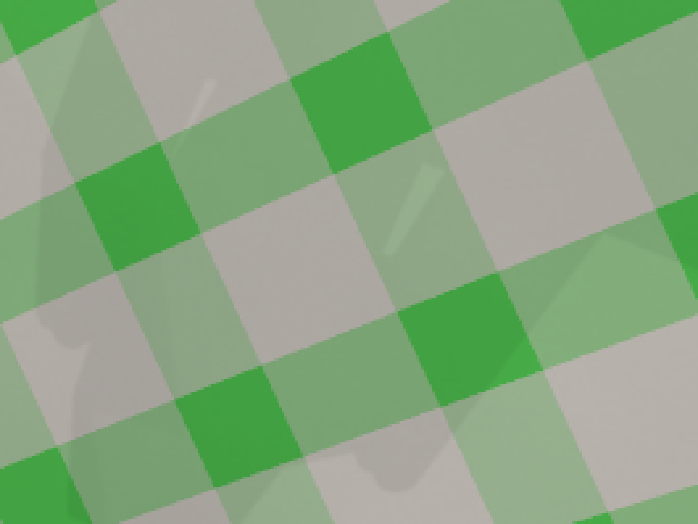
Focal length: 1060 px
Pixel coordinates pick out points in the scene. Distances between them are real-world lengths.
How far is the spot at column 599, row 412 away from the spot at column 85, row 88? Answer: 0.072 m
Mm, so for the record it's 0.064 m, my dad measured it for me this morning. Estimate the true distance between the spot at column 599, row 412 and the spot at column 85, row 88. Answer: 0.064 m
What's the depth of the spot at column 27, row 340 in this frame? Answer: 0.12 m
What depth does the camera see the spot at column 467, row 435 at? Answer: 0.116 m
